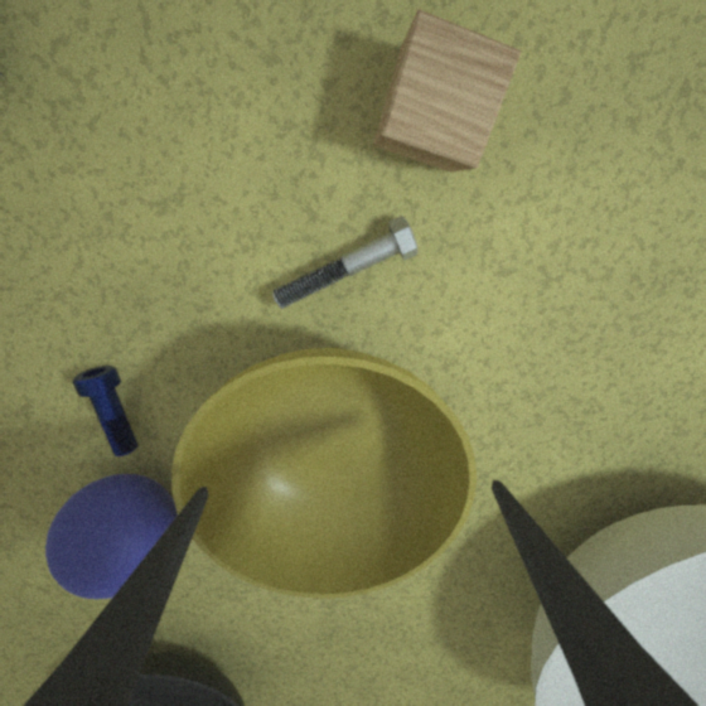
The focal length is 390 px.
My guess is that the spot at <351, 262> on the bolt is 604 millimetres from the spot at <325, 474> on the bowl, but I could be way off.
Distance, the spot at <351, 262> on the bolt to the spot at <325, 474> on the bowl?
119 millimetres or so.
